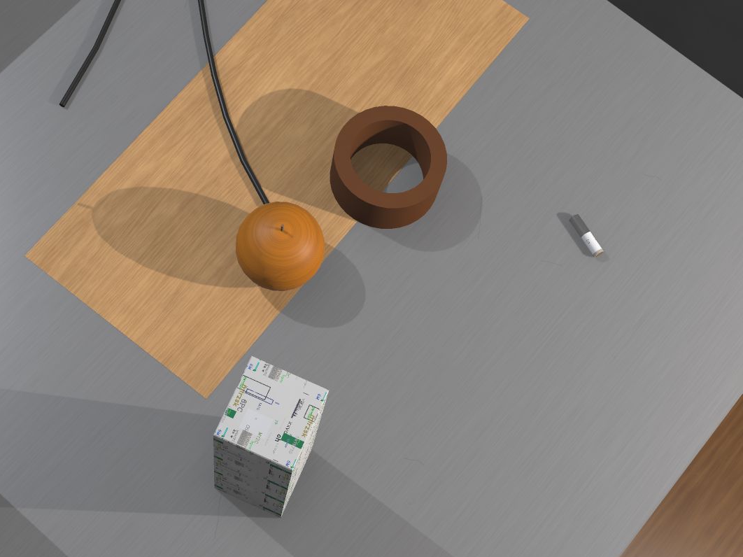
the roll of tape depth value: 1.213 meters
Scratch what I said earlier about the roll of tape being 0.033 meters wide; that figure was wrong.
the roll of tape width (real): 0.104 meters
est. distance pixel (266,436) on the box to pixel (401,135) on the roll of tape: 0.402 meters
